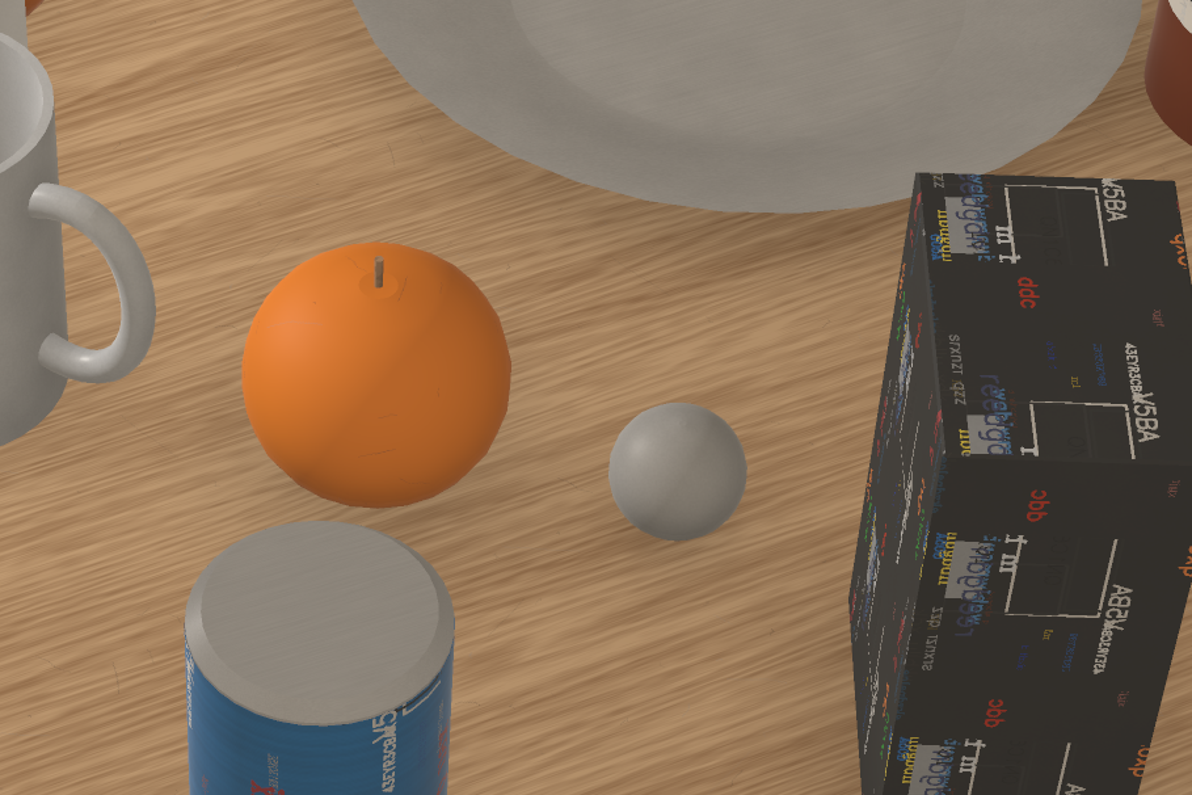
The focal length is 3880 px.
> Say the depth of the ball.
109.8 cm.
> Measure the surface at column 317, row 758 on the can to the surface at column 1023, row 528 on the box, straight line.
18 cm.
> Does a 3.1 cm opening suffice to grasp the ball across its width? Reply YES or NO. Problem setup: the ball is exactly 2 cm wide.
YES.
